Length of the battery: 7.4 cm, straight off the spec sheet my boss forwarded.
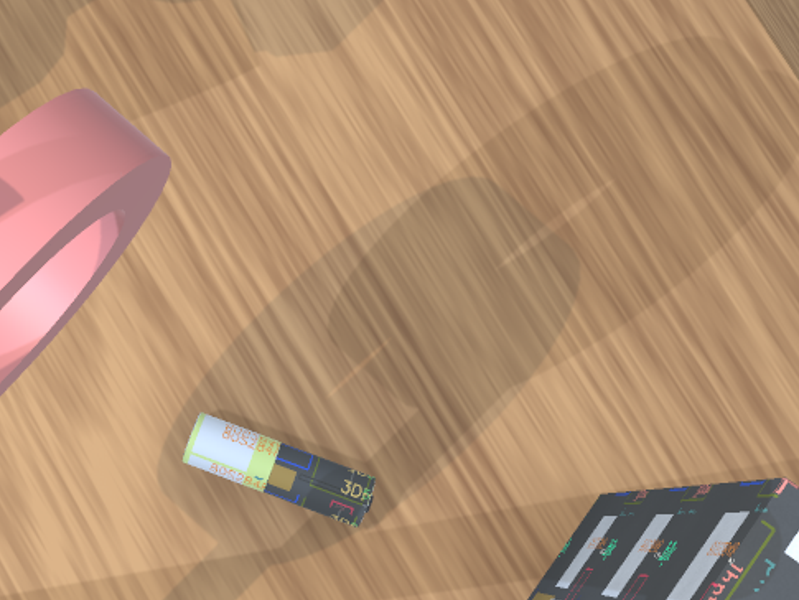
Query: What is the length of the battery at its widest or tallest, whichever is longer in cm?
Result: Along its longest axis, the battery measures 7.4 cm.
